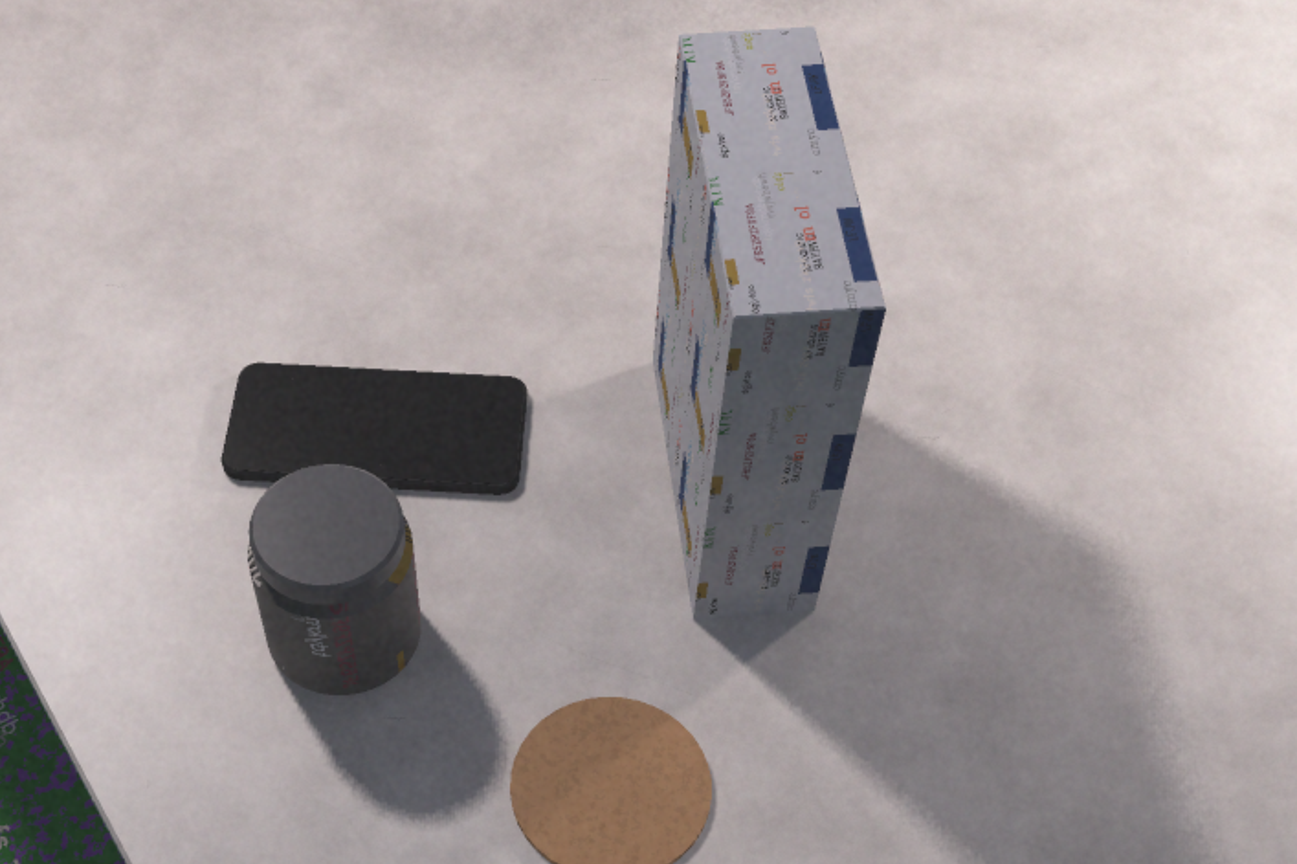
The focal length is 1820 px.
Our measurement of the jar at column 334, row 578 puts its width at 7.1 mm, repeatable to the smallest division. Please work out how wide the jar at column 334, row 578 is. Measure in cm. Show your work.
7.1 mm can't be right, so I'll go by the picture.
Distance from the camera ≈ 82.1 cm
Edge pixels: (258, 598), (413, 561)
Apparent size = √((413 − 258)² + (598 − 561)²) = 159 px
Physical size = distance from the camera × apparent size / focal length = 82.1 × 159 / 1820 = 7.2 cm
